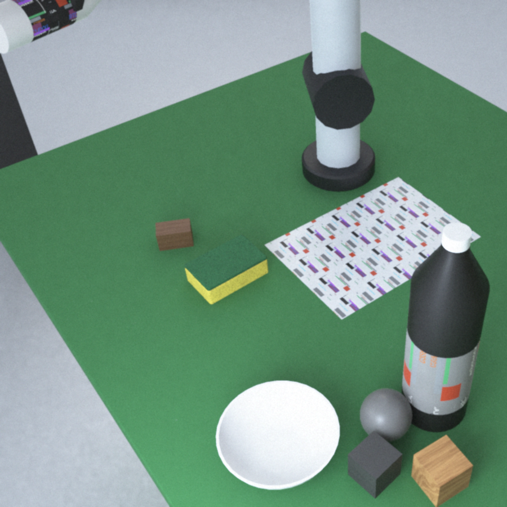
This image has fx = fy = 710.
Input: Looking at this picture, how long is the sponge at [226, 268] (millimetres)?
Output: 116
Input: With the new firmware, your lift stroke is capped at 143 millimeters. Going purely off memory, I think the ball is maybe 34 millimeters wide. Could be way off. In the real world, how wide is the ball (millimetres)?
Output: 65
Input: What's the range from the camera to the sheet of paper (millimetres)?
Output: 1188
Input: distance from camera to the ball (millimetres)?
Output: 878
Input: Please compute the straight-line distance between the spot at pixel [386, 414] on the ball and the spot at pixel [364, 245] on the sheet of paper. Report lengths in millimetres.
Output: 375
